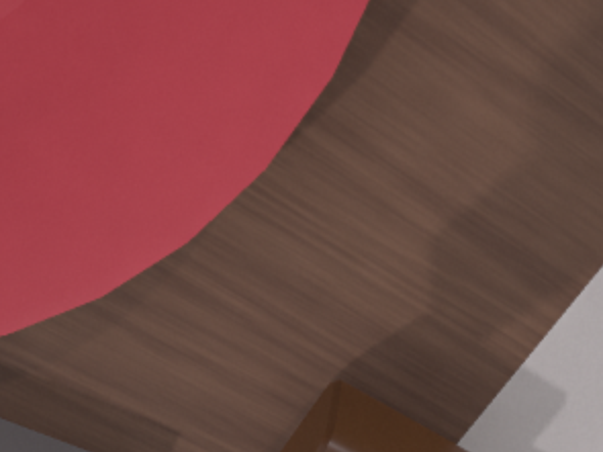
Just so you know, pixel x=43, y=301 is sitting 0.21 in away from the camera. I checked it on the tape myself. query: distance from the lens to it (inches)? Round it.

It looks closer to 5 in, so I'd double-check that 0.21 in.

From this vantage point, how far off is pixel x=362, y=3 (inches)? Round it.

4 in

